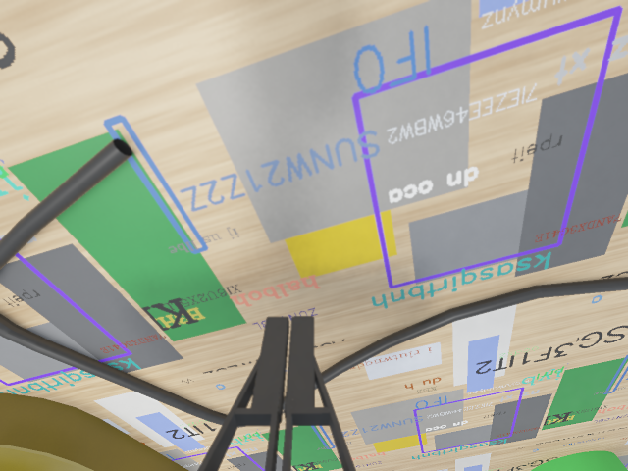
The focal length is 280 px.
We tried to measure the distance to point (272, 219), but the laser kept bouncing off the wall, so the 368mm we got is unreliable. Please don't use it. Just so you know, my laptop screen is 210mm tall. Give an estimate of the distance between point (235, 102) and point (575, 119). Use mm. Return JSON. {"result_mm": 112}
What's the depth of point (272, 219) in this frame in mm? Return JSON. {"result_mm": 108}
